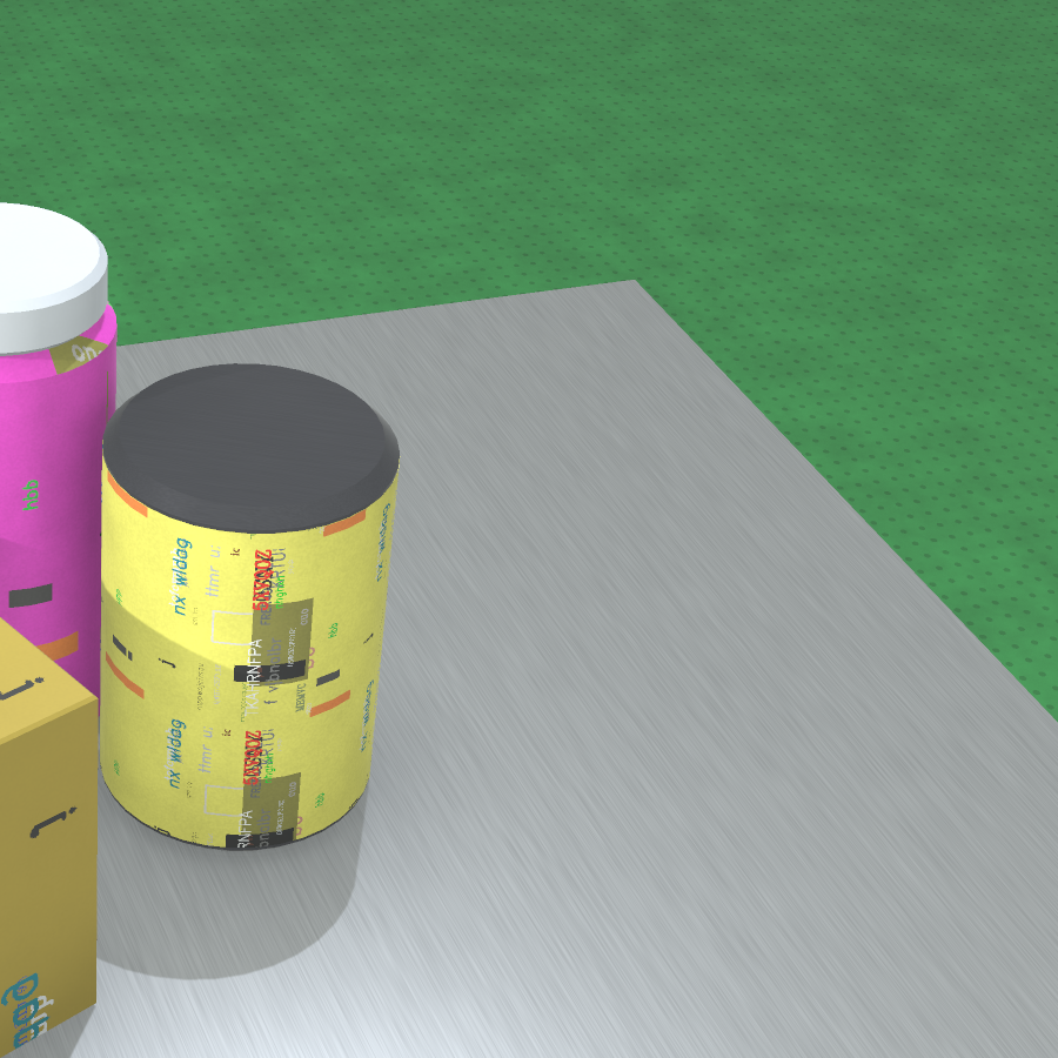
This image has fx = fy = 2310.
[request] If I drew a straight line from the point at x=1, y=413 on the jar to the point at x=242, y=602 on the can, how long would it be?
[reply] 75 millimetres.
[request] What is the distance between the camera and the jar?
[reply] 562 millimetres.
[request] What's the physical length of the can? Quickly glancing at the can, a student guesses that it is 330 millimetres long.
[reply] 126 millimetres.
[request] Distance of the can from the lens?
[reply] 557 millimetres.
